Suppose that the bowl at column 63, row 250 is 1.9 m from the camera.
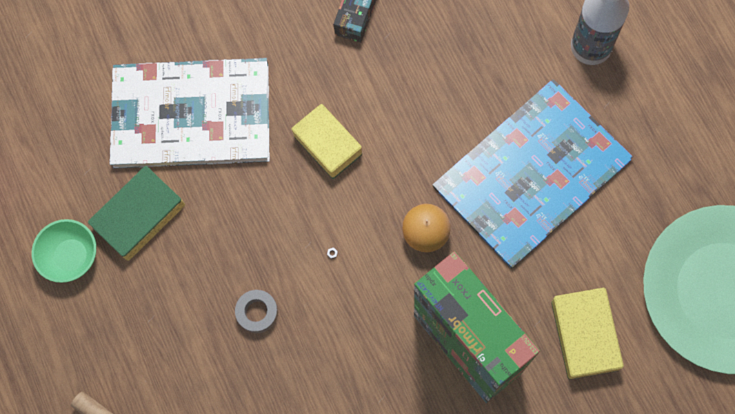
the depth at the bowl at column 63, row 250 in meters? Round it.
1.9 m.
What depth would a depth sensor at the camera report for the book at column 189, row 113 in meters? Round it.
Roughly 1.9 m.
